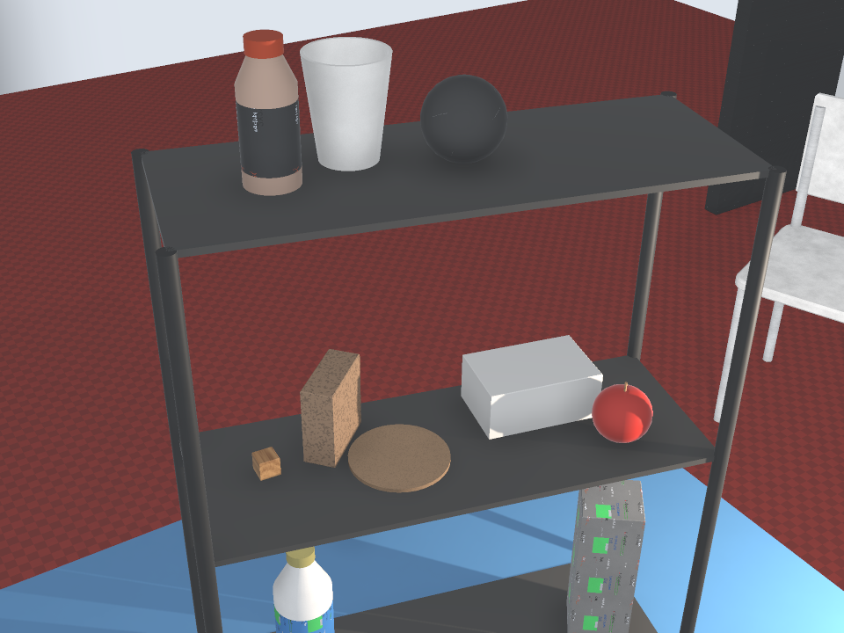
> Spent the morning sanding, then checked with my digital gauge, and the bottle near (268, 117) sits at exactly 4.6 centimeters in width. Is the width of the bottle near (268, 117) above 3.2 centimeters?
Yes.
